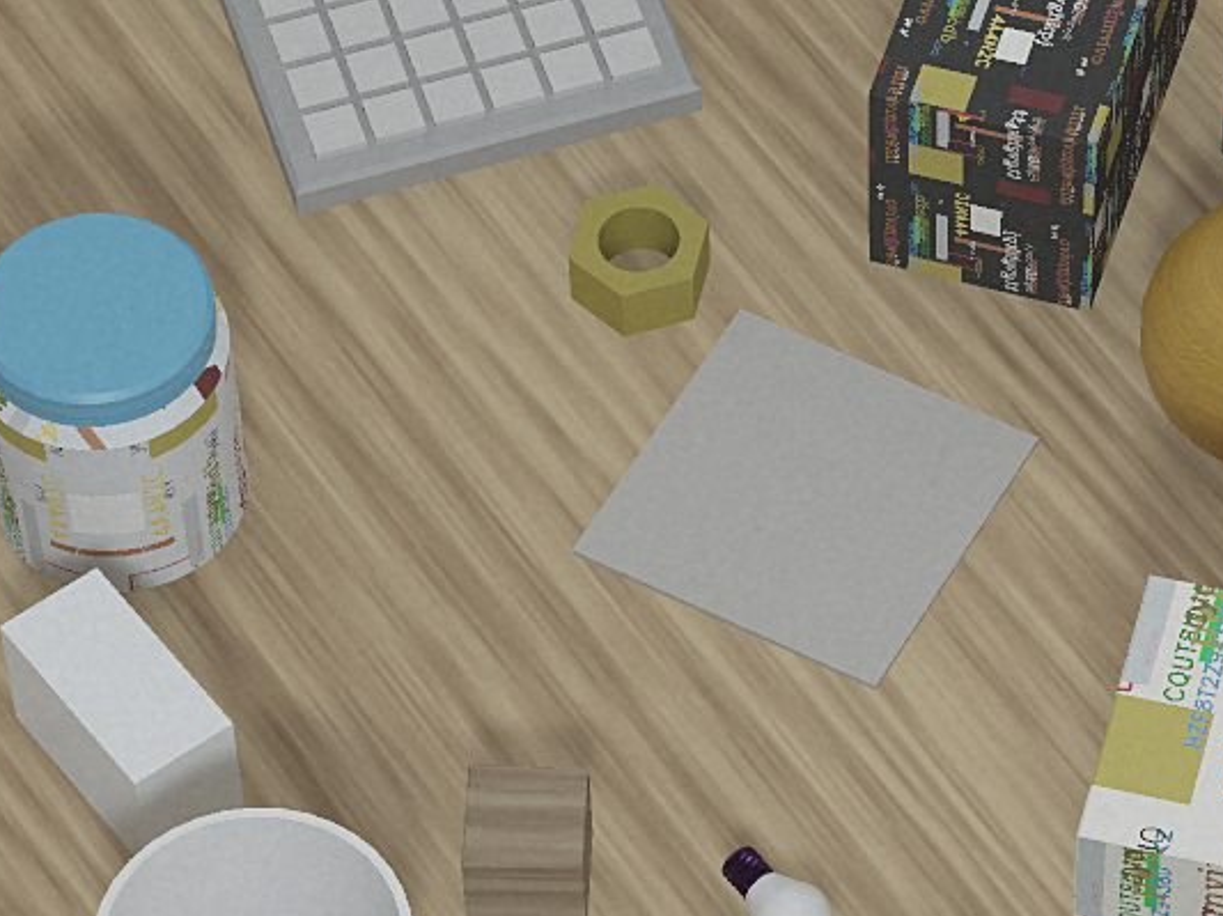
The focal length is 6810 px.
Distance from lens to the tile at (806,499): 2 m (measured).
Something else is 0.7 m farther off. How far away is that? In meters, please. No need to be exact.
It works out to 2.7 m.
